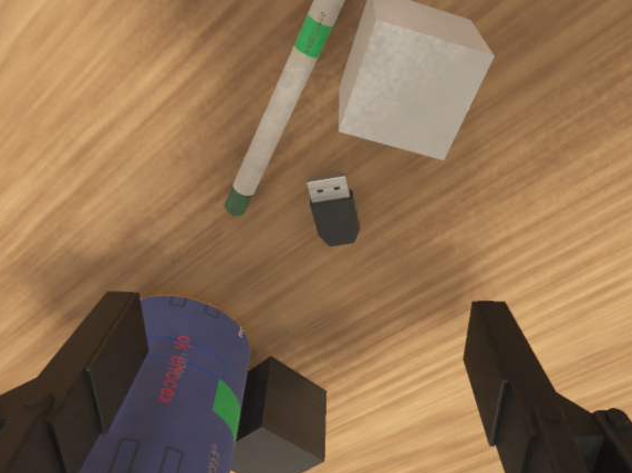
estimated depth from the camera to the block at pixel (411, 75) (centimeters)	13.9
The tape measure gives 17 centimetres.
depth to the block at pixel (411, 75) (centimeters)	17
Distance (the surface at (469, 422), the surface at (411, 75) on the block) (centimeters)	26.5
